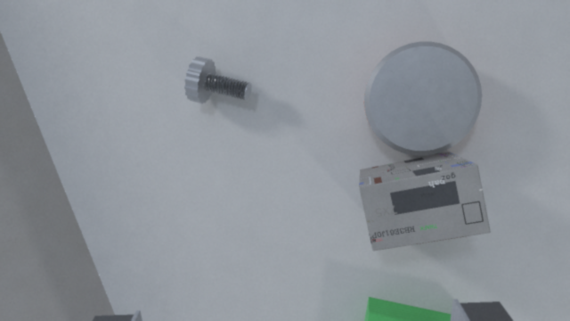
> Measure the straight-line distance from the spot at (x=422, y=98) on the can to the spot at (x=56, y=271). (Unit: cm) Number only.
57.4
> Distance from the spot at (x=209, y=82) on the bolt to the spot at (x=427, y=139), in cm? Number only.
18.1
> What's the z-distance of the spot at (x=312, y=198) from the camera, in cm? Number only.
36.5
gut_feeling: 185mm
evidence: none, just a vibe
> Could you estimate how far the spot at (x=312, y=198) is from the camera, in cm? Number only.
36.5
